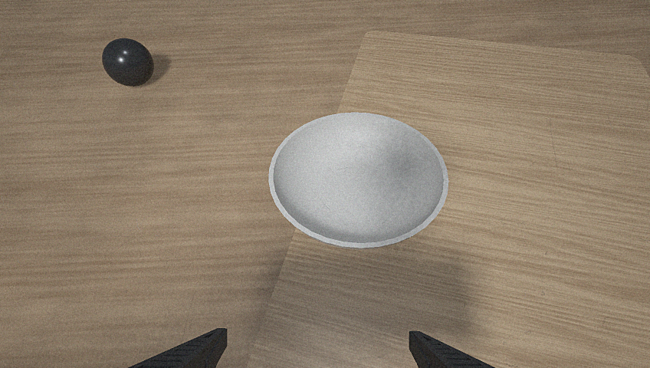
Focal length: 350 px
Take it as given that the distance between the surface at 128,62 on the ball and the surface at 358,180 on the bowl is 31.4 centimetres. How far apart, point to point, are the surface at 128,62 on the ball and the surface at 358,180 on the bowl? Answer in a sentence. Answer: The segment joining the surface at 128,62 on the ball and the surface at 358,180 on the bowl has a length of 31.4 centimetres.
